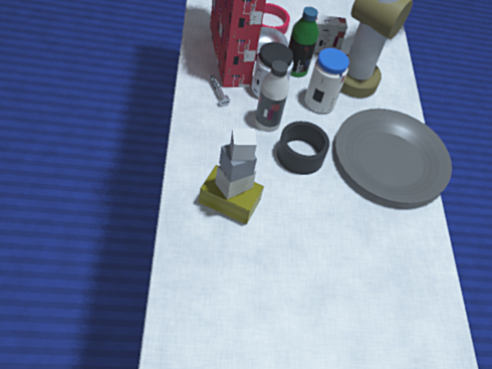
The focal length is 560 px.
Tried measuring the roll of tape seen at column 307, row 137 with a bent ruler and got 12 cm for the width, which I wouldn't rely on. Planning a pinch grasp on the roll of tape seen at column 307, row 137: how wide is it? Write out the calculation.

Depth ≈ 103.9 cm
Edges: (279, 140), (325, 155)
Size in pixels = √((325 - 279)² + (155 - 140)²) = 48 px
True size = depth · size in pixels / focal length = 103.9 · 48 / 560 = 8.9 cm
